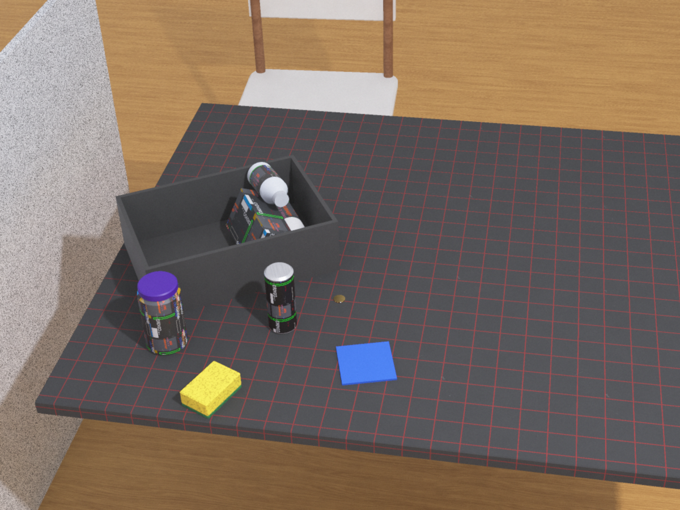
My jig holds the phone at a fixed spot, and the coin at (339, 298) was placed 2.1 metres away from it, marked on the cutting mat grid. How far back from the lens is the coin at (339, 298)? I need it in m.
2.1

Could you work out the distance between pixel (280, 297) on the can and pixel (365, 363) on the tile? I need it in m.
0.19

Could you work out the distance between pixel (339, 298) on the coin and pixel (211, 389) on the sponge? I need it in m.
0.35

